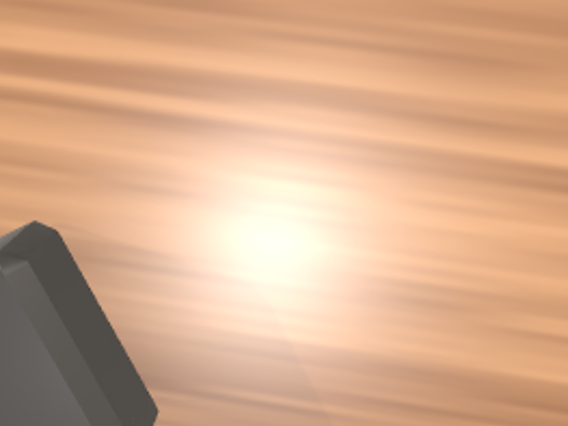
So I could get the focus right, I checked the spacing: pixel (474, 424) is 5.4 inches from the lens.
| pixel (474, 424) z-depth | 5.4 inches. |
